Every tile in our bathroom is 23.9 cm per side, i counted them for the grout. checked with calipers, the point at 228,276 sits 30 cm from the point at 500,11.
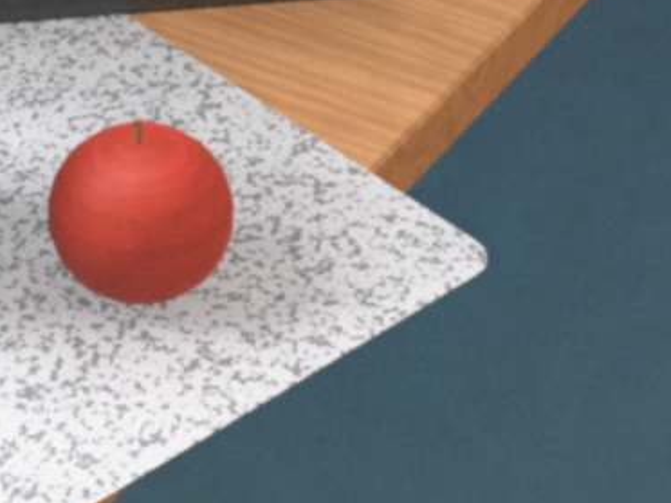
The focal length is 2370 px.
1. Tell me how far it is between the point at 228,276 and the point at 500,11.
30 cm
